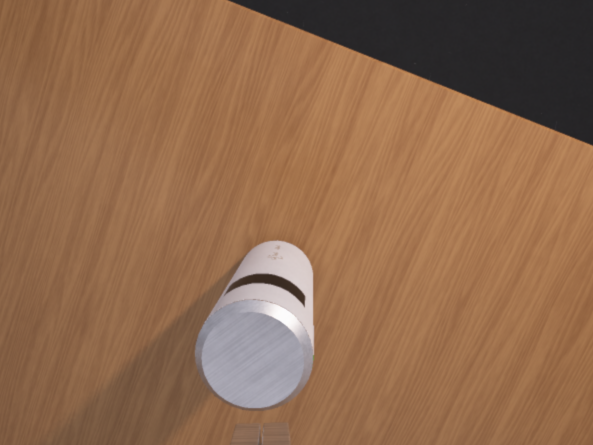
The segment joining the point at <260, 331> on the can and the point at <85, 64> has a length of 23.4 centimetres.
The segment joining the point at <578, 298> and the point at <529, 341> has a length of 4.6 centimetres.
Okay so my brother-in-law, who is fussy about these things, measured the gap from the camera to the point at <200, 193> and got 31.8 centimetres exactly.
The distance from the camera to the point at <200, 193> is 31.8 centimetres.
